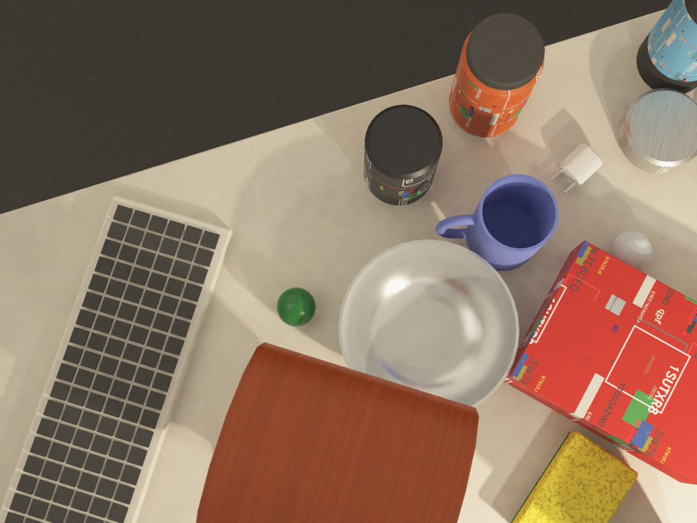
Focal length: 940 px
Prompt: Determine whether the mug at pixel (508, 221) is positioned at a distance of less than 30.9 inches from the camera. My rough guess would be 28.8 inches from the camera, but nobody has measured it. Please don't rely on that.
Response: nope

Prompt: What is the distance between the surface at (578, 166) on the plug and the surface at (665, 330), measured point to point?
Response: 7.5 inches

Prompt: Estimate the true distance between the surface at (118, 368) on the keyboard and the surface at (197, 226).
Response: 6.5 inches

